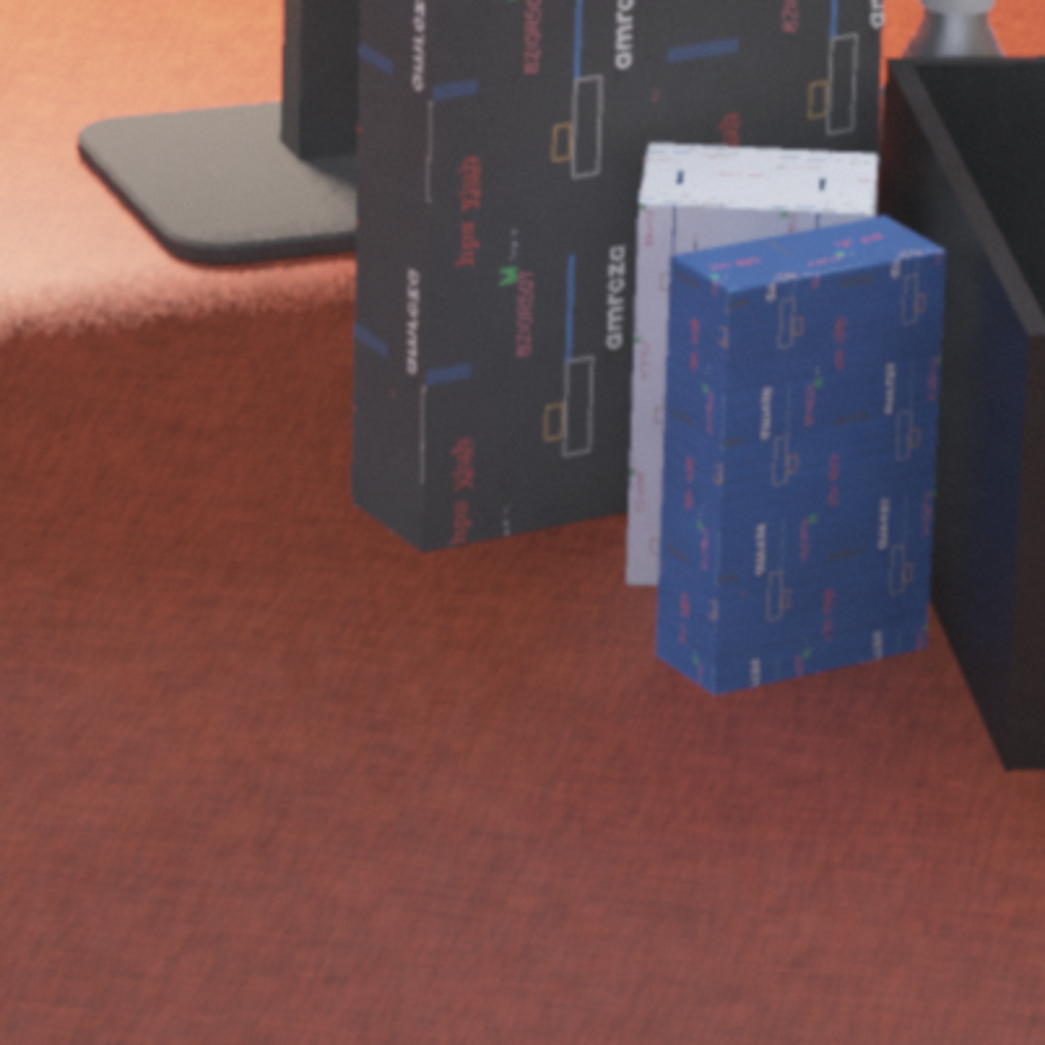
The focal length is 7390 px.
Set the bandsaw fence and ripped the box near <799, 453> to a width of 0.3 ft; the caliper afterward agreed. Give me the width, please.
That's given as 0.3 ft.
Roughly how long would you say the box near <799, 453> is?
It's 0.5 ft long.
